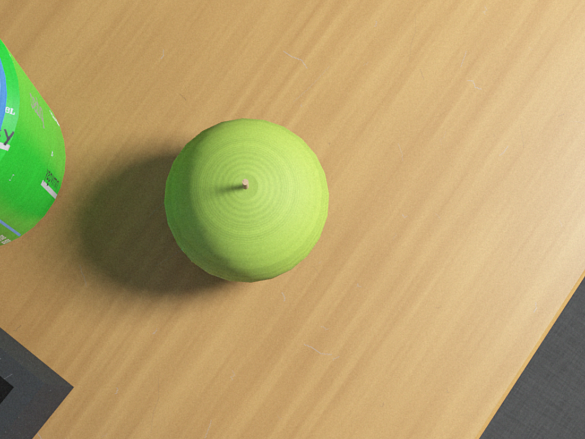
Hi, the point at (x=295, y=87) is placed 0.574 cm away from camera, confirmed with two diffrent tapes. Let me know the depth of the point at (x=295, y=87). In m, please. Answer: That 0.574 cm doesn't fit this picture. I'd estimate 0.574 m.
